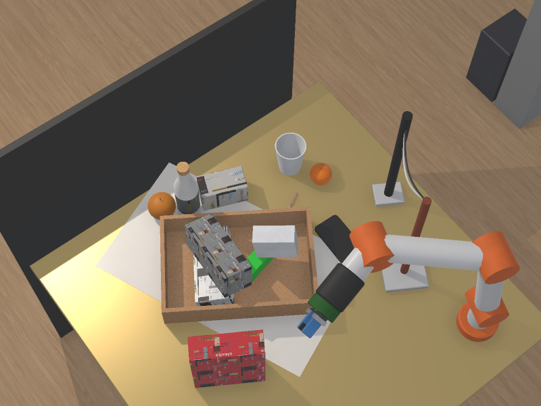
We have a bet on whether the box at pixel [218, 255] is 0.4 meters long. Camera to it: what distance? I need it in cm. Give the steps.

Physical size ≈ 21.1 cm
Opposite edges: (194, 220), (243, 288)
Apparent size = √((243 - 194)² + (288 - 220)²) = 84 px
Focal length ≈ 930 px
Distance from the camera = focal length × physical size / apparent size = 930 × 21.1 / 84 = 233.6 cm
